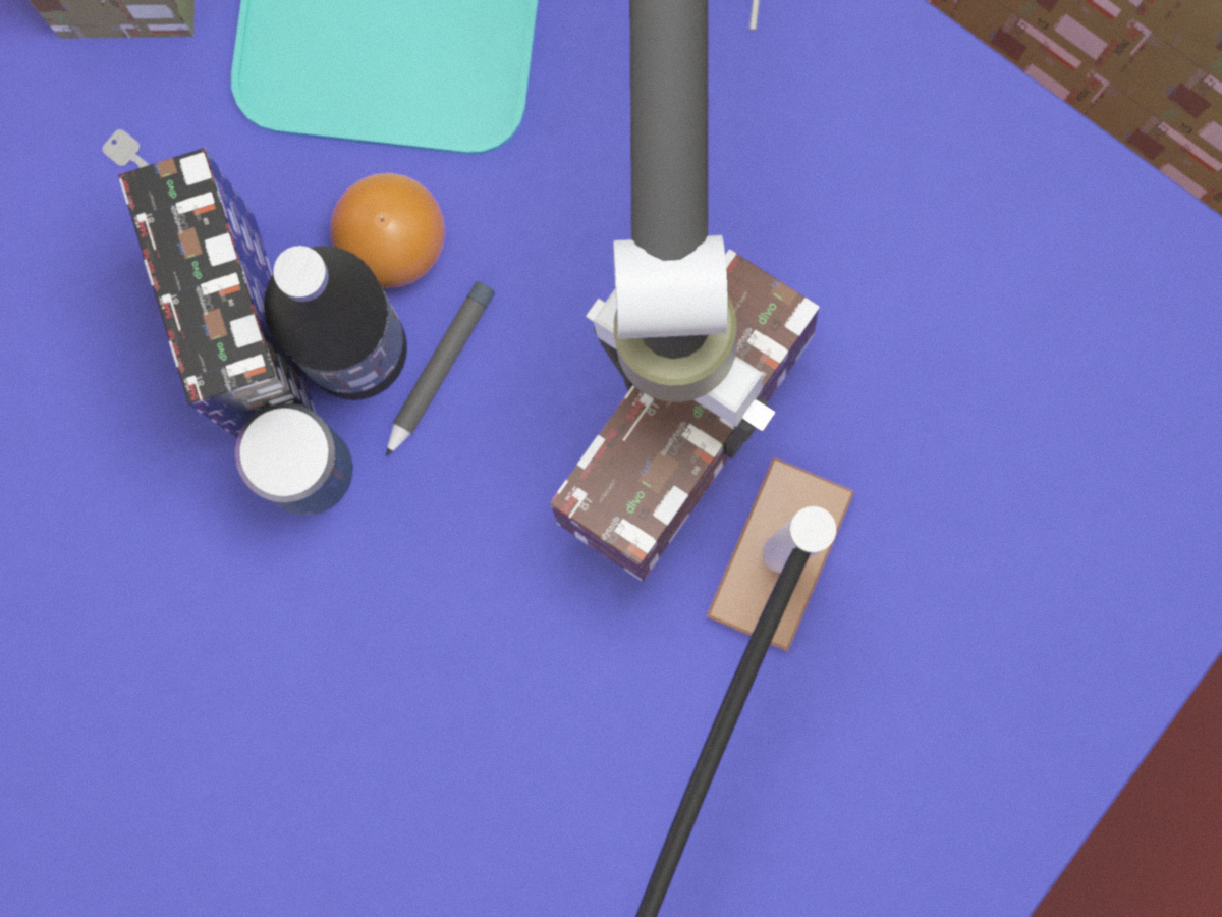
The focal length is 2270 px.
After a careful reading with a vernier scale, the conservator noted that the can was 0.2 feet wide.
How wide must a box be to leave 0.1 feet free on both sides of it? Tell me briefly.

That would be 0.4 feet.

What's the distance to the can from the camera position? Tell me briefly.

The can sits 4.7 feet from the camera.

